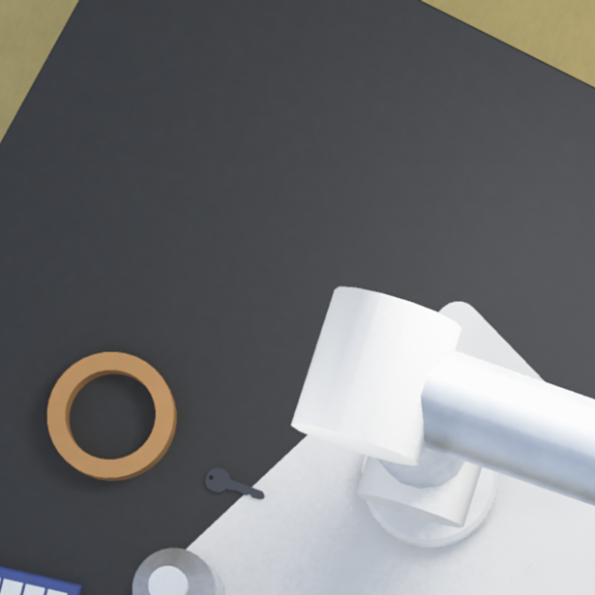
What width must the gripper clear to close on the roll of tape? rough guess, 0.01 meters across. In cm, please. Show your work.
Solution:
Depth ≈ 237.9 cm
Edges: (66, 370), (157, 461)
Size in the image = √((157 - 66)² + (461 - 370)²) = 129 px
Focal length ≈ 2840 px
Actual size = depth × size in the image / focal length = 237.9 × 129 / 2840 = 10.8 cm
